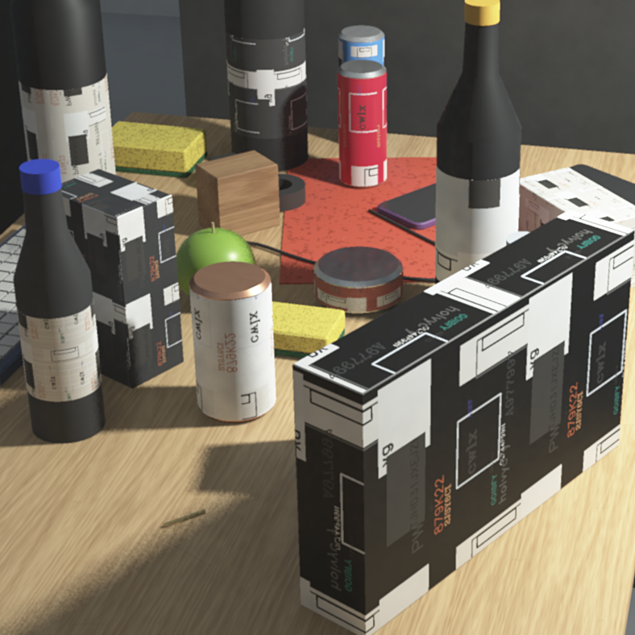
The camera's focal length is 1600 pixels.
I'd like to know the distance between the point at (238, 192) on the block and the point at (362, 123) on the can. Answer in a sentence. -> My estimate is 0.17 meters.
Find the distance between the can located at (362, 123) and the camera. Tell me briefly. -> Roughly 1.73 meters.
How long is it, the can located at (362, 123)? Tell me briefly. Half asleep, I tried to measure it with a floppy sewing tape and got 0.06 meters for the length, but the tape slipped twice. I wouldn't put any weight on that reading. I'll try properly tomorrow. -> 0.14 meters.
